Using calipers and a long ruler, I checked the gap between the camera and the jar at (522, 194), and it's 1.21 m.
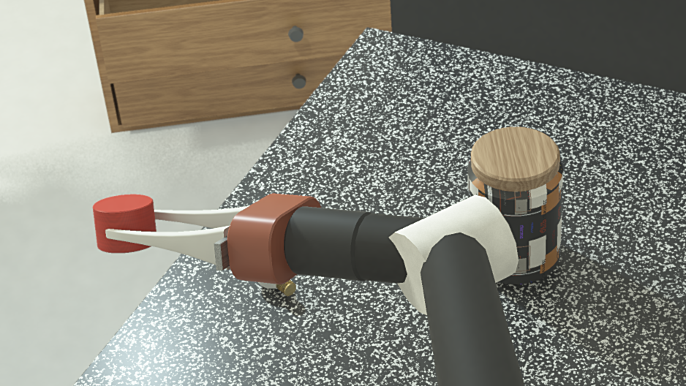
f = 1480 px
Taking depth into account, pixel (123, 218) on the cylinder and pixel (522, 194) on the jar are 0.32 m apart.
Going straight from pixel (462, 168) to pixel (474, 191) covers 0.18 m.
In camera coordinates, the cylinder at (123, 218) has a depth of 1.15 m.
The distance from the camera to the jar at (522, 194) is 1.21 m.
